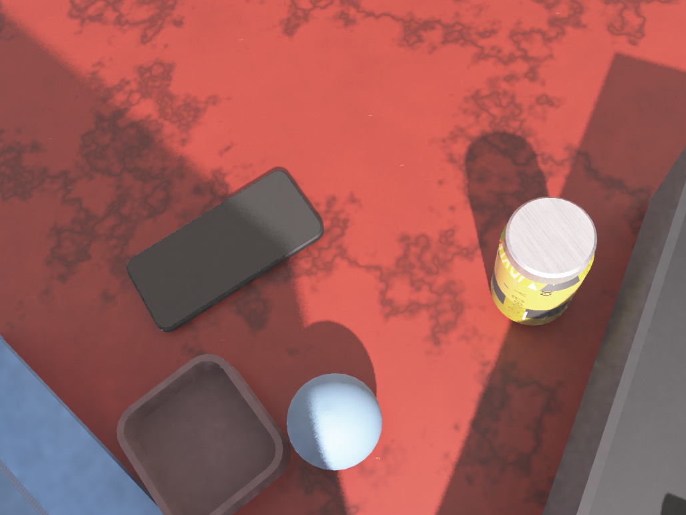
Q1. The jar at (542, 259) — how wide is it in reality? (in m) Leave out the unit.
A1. 0.061

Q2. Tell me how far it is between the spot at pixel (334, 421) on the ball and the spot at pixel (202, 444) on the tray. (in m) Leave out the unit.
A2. 0.127

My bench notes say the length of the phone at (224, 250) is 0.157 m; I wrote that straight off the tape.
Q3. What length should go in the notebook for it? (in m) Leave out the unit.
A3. 0.157

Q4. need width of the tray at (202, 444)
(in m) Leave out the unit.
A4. 0.098

